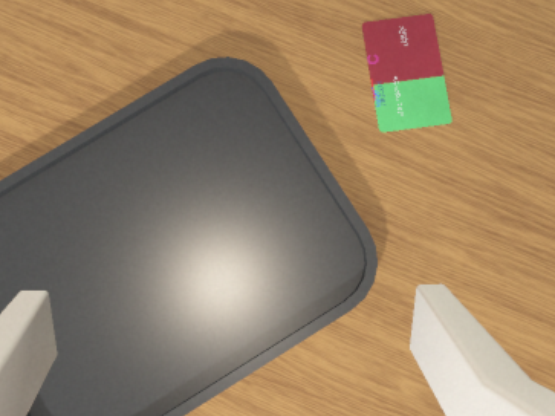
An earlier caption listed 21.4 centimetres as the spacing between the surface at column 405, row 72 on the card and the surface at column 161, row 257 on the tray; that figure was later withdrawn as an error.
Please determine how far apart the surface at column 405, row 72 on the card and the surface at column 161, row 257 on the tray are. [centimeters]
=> 22.5 centimetres
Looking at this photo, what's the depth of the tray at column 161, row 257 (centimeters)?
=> 40 centimetres
